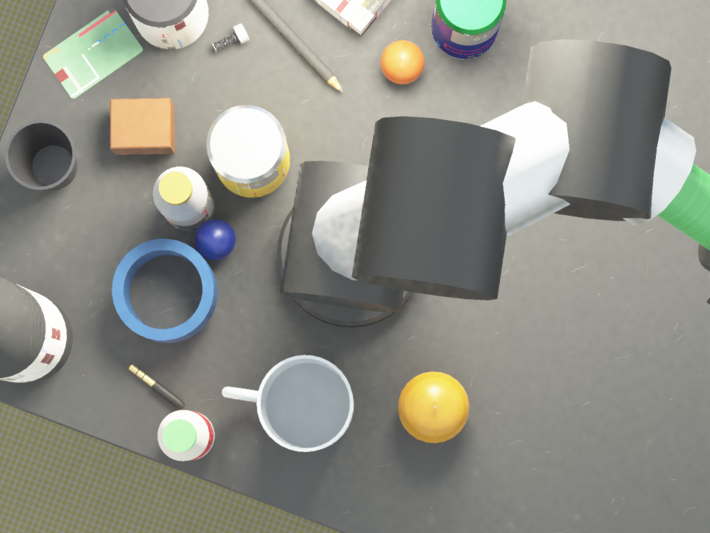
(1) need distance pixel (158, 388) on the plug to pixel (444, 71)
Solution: around 0.42 m
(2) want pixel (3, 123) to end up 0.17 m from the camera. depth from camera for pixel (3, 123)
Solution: around 2.47 m
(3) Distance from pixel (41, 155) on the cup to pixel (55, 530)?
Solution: around 0.74 m
